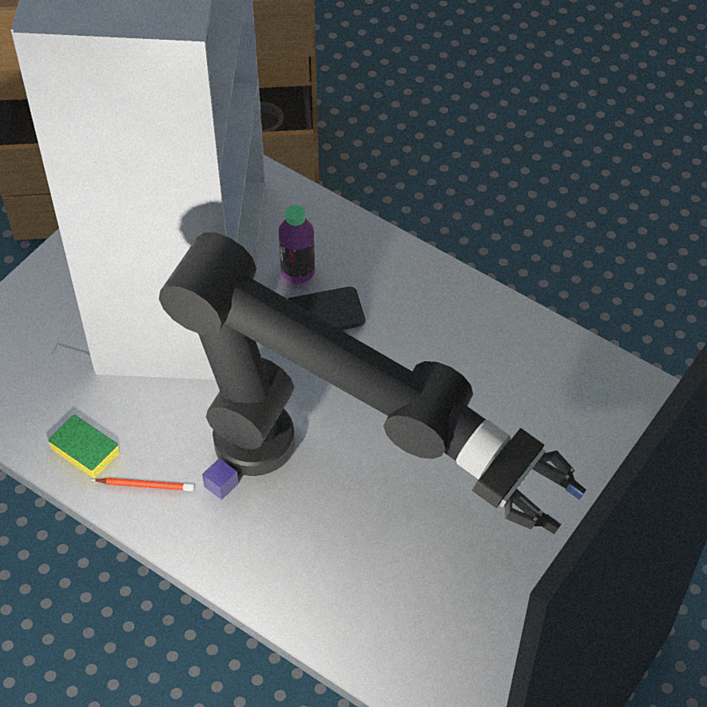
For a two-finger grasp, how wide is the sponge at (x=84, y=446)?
0.2 ft
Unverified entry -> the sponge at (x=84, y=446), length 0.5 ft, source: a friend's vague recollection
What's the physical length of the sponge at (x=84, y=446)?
0.3 ft
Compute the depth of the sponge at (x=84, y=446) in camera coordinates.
7.1 ft
